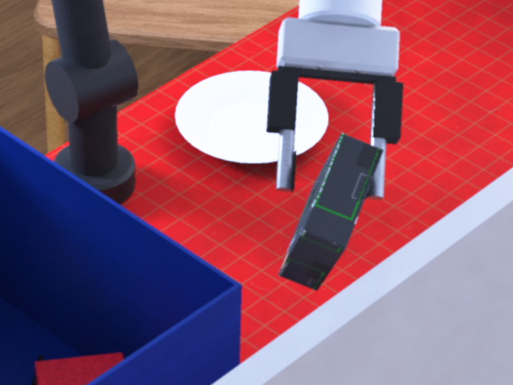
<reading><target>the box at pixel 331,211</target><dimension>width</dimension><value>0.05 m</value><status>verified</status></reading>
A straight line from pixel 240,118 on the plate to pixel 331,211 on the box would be 0.7 m long.
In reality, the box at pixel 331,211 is 0.05 m wide.
